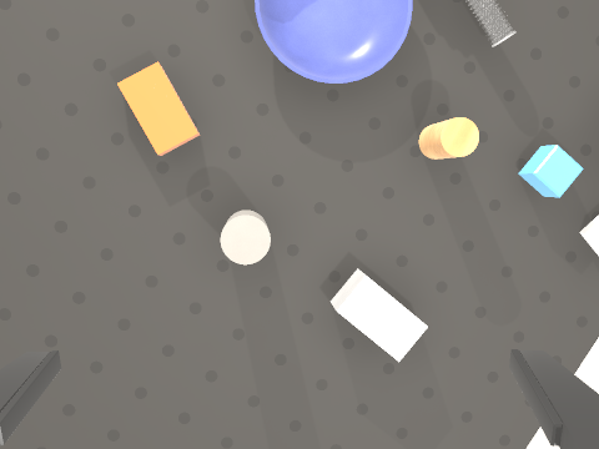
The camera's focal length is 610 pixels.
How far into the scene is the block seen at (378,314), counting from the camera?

Around 43.6 cm.

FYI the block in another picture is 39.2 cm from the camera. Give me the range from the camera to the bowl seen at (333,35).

Estimated at 44.8 cm.

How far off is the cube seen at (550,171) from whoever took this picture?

Roughly 44.5 cm.

